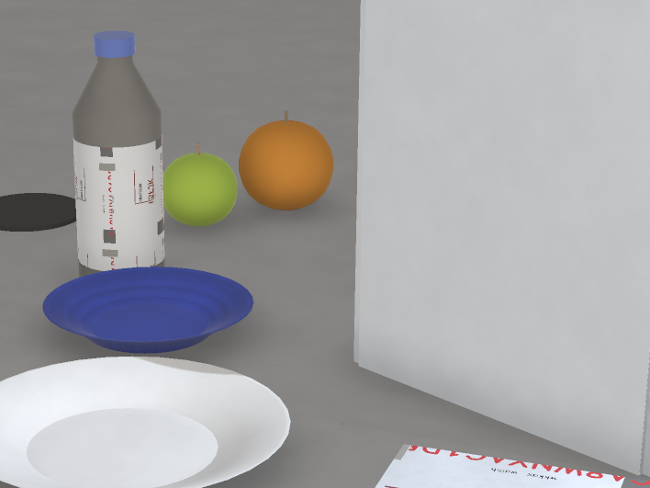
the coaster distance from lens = 1.53 meters
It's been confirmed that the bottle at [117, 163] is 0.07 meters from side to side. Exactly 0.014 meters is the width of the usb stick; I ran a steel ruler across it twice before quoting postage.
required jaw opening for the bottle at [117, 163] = 0.07 meters
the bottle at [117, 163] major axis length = 0.19 meters
